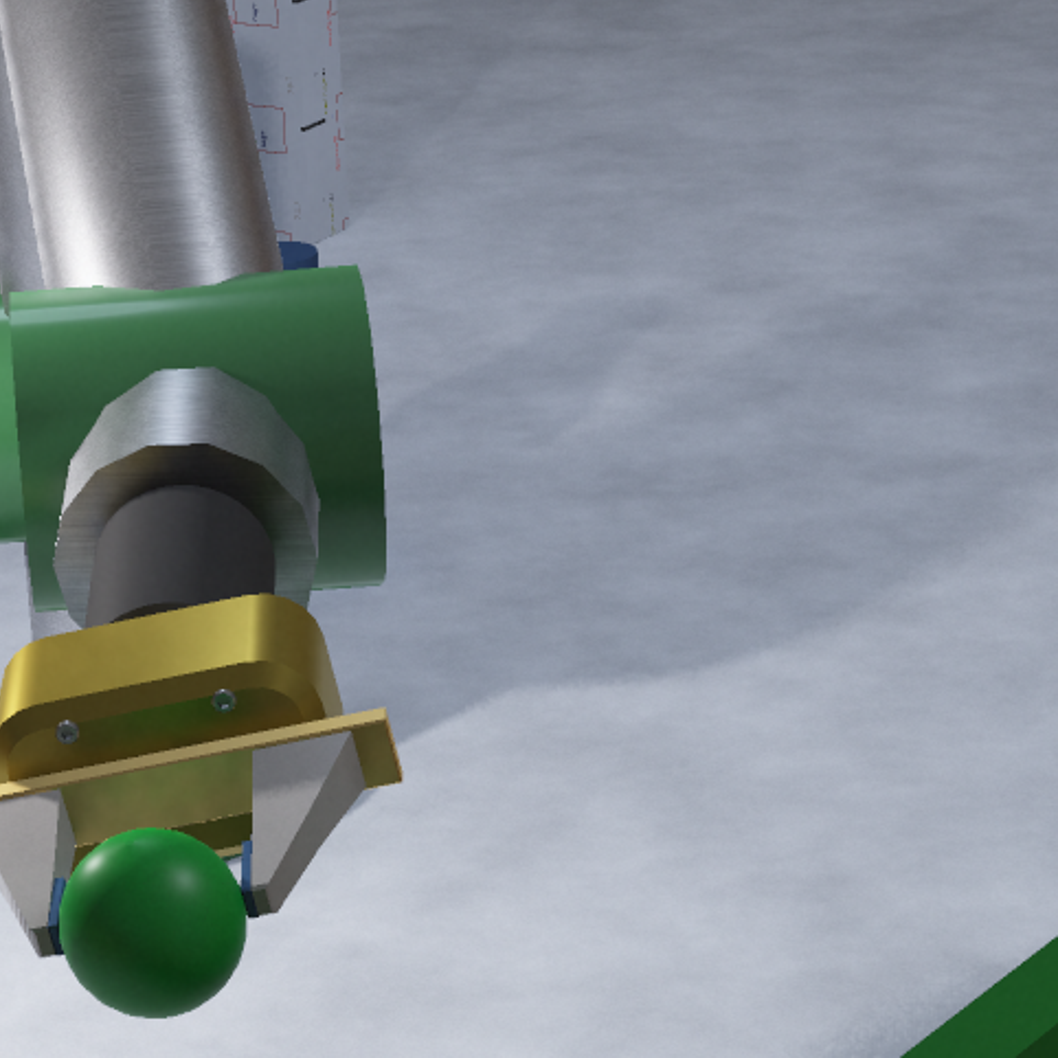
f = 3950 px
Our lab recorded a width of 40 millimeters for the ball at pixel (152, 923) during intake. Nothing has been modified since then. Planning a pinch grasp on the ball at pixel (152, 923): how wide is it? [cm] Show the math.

Physical size ≈ 4.0 cm (given)
There's nothing to calculate: the width is 4.0 cm.
